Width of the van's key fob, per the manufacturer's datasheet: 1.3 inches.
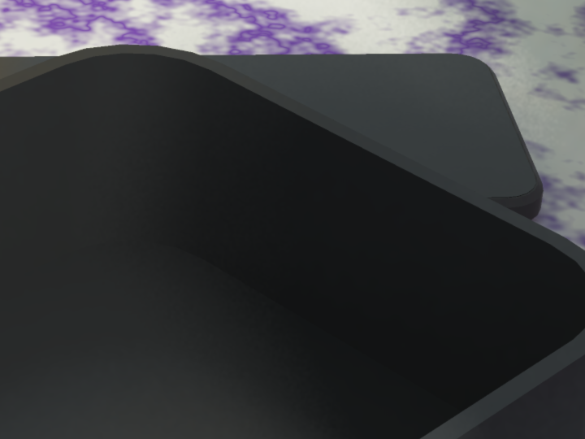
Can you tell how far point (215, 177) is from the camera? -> Point (215, 177) sits 18 inches from the camera.
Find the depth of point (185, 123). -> Point (185, 123) has a depth from the camera of 17.9 inches.
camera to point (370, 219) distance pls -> The scene depth at point (370, 219) is 16.8 inches.
